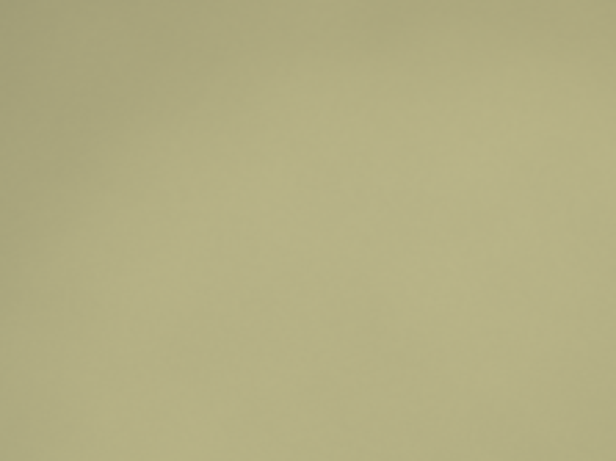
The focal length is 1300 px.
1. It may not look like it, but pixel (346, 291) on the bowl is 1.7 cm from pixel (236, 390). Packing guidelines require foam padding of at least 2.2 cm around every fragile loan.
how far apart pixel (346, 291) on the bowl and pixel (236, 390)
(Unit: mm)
It comes to 17mm.
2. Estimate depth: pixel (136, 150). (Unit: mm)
124mm.
